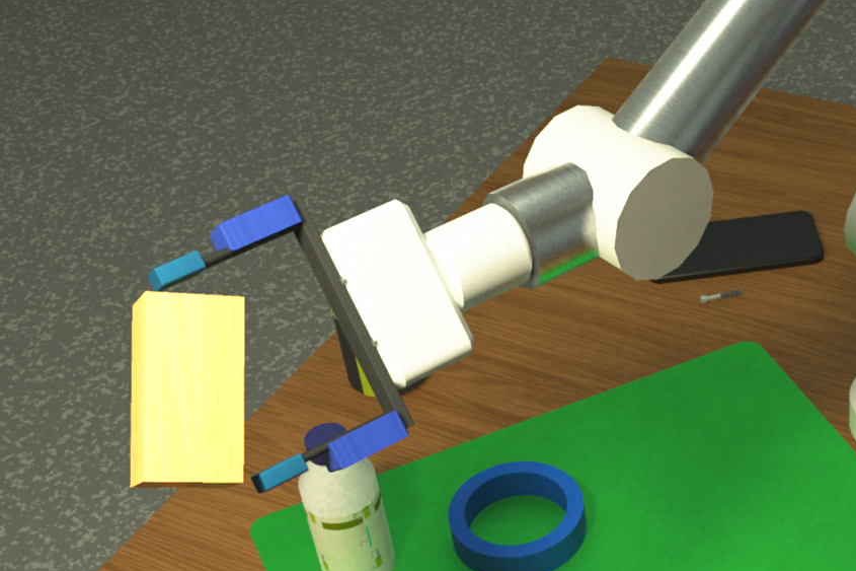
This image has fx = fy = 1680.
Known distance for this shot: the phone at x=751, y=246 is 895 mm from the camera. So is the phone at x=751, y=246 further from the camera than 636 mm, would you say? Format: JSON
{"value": true}
